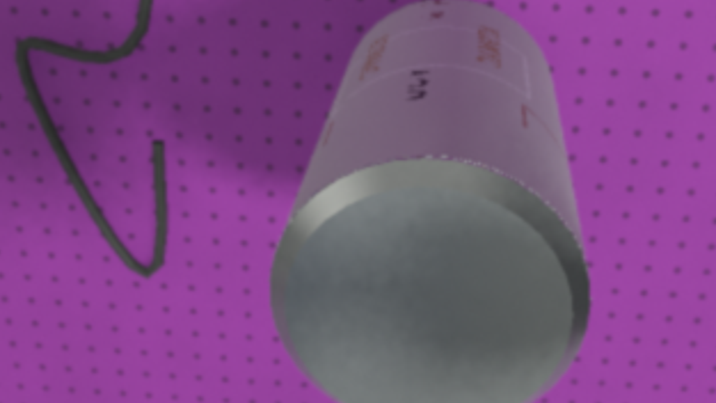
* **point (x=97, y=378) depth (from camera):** 36.7 cm
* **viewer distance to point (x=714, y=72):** 28 cm
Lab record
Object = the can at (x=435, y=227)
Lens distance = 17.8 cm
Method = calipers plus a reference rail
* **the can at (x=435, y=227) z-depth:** 17.8 cm
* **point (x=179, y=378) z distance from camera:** 36.1 cm
